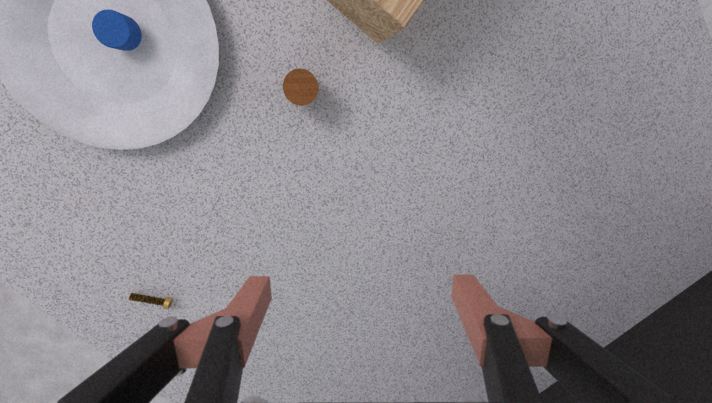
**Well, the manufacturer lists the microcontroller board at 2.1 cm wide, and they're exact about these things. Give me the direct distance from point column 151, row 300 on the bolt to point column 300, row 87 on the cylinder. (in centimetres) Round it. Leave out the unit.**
26

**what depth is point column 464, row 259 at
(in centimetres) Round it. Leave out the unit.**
42

